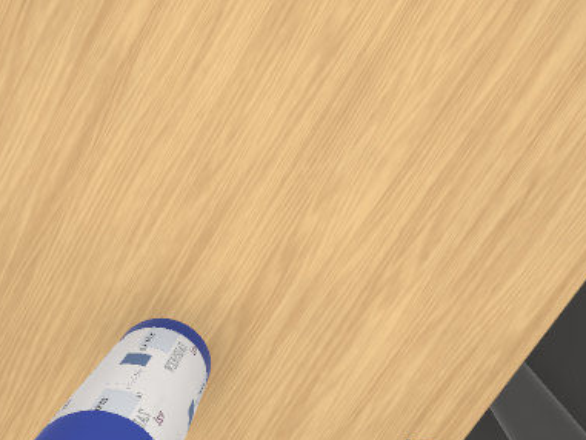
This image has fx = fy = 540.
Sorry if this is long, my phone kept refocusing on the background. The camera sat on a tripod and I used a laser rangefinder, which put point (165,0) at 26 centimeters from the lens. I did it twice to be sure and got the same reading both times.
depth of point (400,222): 28 centimeters.
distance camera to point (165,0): 26 centimeters.
